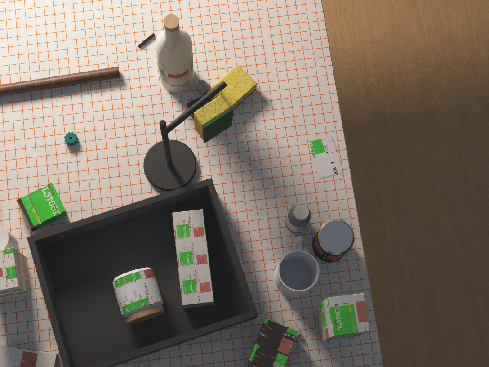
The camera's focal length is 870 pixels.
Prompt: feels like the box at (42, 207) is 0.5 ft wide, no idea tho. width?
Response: Roughly 0.3 ft.

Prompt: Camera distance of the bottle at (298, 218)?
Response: About 5.8 ft from the camera.

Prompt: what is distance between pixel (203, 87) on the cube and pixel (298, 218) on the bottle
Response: Estimated: 1.2 ft.

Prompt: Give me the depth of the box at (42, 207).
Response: It's 6 ft away.

